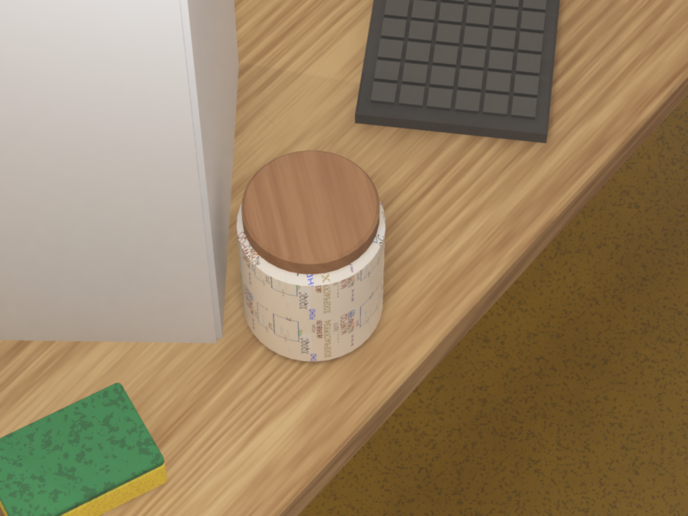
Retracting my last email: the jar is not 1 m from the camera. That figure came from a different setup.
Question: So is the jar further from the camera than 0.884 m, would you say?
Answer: Yes

